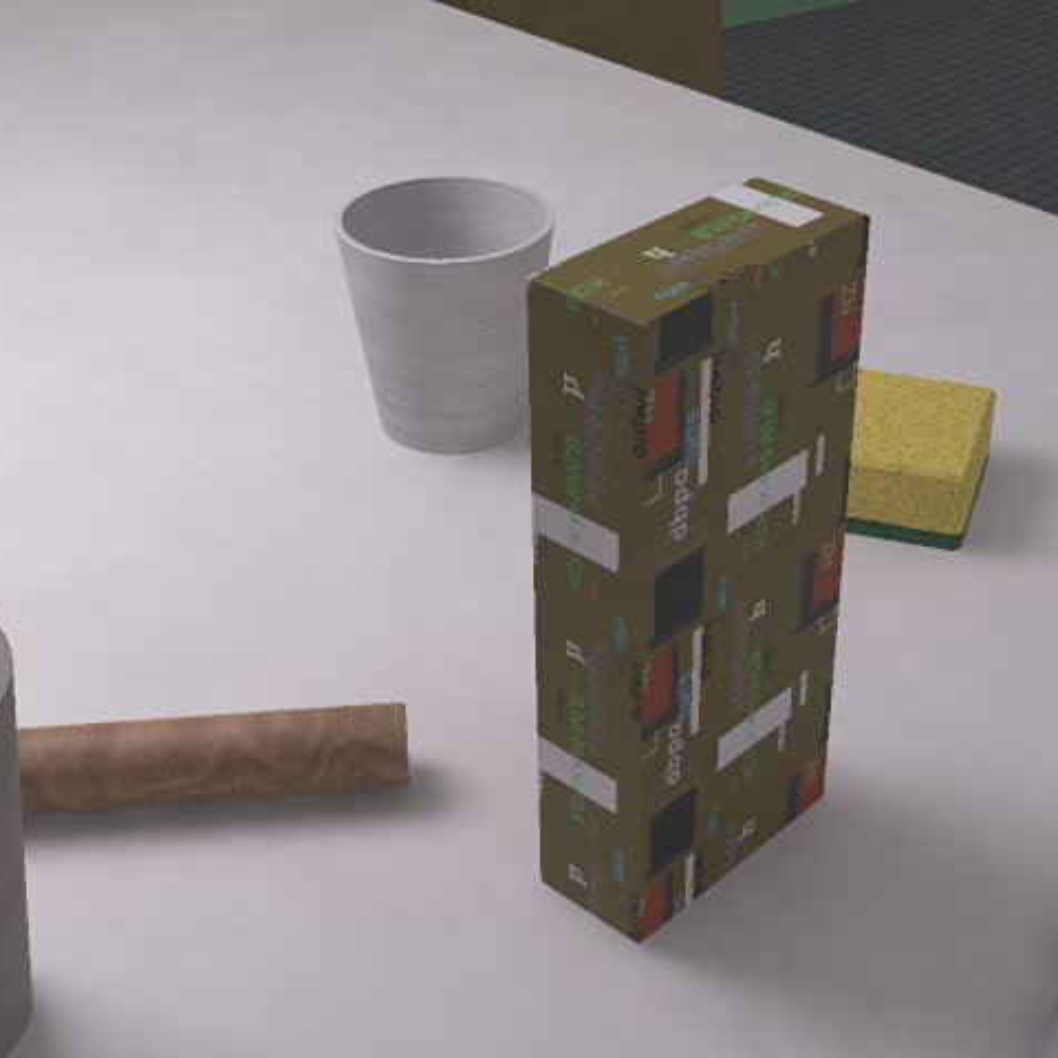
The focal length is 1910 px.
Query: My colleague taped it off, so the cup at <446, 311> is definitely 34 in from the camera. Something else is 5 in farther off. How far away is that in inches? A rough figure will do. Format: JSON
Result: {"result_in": 39}
